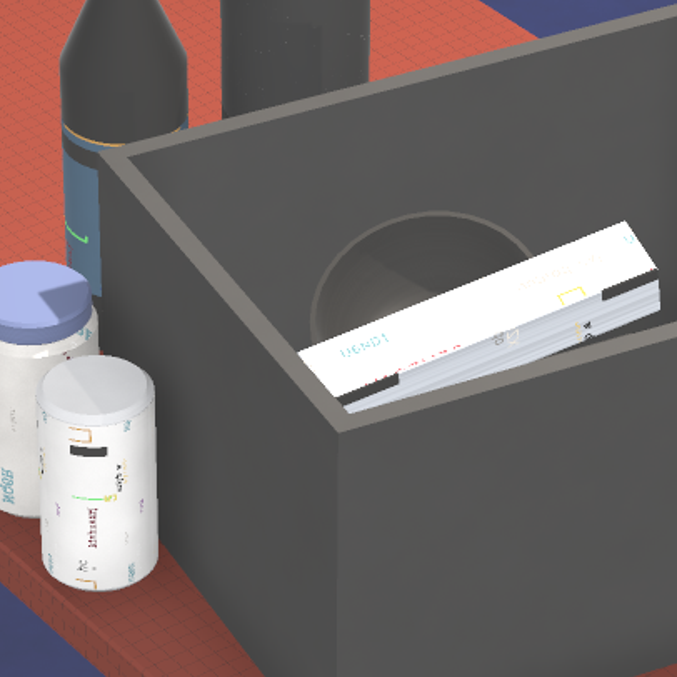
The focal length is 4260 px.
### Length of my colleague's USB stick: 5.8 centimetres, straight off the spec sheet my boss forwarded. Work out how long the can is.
I'd say 13 centimetres.

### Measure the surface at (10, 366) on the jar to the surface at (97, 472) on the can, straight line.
9 centimetres

